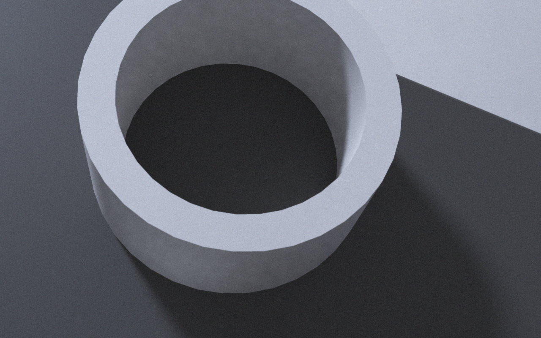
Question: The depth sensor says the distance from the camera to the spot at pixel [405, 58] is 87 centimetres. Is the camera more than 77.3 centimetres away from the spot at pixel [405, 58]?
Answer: yes

